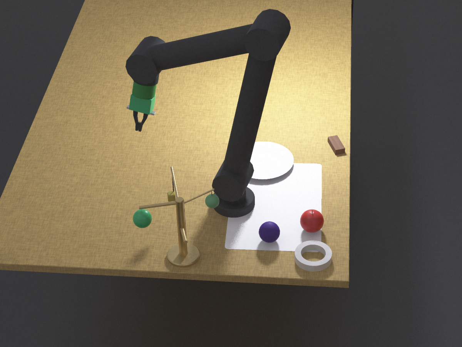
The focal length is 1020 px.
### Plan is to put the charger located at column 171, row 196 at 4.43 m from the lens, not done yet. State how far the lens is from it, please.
about 3.2 m

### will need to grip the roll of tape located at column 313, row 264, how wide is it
about 0.11 m

